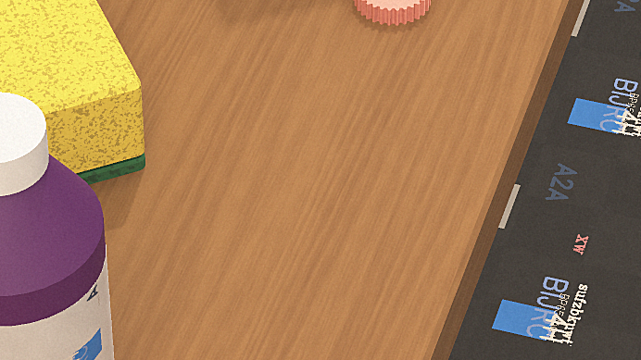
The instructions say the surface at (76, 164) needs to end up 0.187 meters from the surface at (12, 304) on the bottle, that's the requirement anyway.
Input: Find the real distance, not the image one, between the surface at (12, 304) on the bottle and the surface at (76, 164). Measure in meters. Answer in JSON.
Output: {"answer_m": 0.154}
